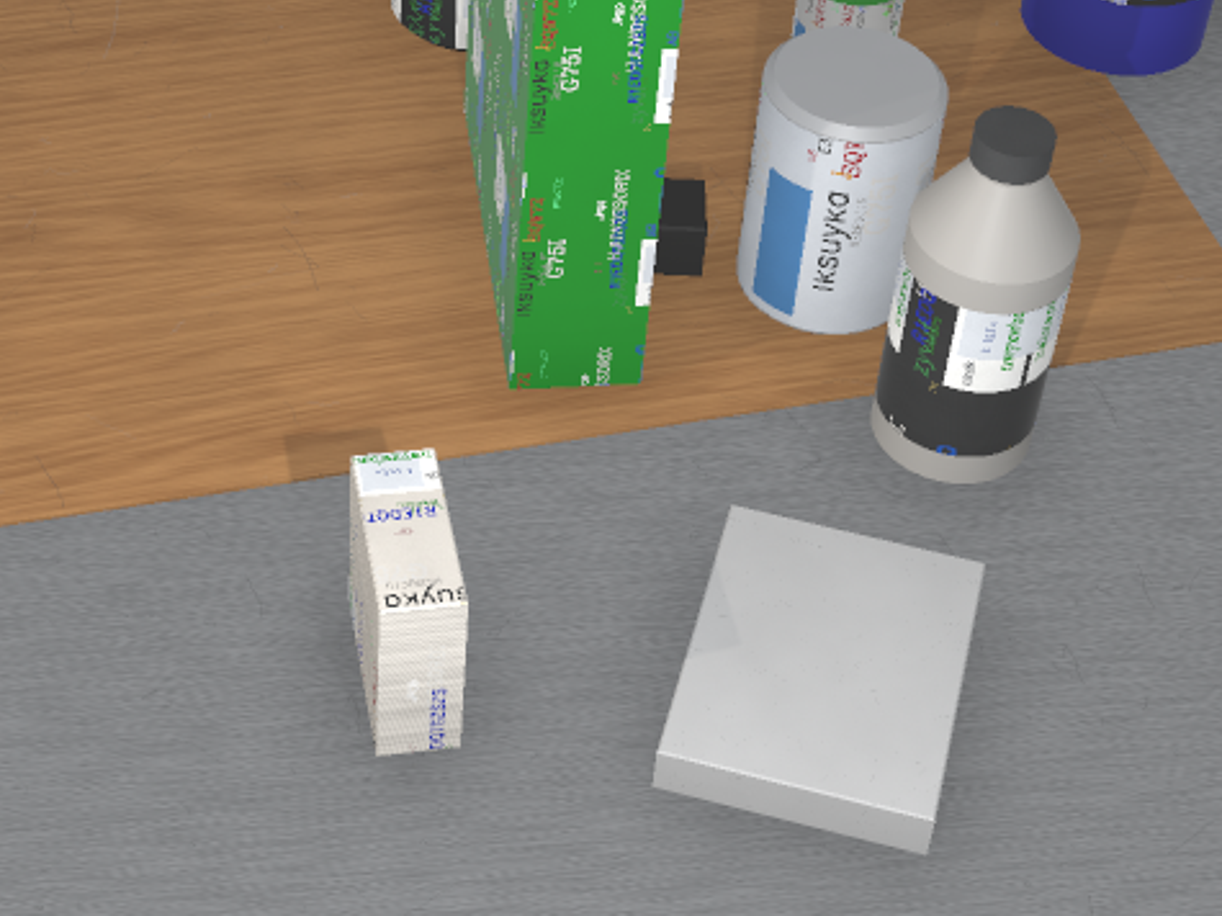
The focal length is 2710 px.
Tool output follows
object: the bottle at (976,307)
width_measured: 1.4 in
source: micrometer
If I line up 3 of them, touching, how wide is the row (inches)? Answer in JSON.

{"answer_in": 4.2}

